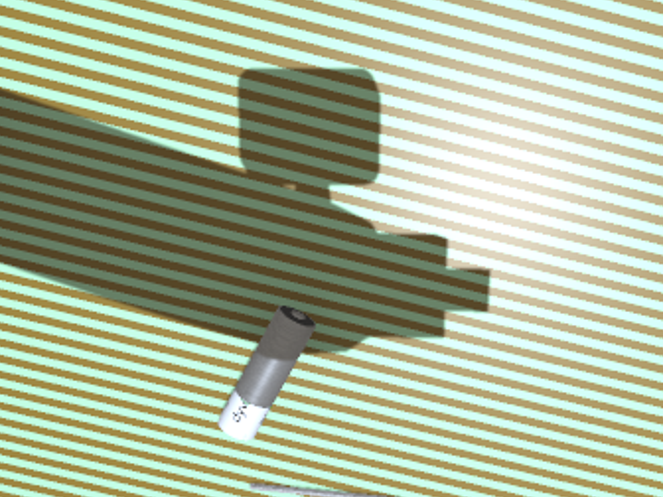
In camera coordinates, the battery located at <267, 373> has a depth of 0.307 m.
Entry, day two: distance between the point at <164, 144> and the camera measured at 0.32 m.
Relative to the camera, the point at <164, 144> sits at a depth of 0.32 m.
